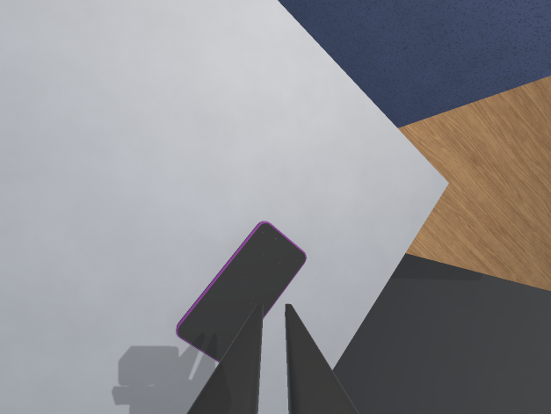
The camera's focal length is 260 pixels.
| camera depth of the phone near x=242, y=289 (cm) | 30.5 |
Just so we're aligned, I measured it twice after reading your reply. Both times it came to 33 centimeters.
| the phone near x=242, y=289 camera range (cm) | 33 |
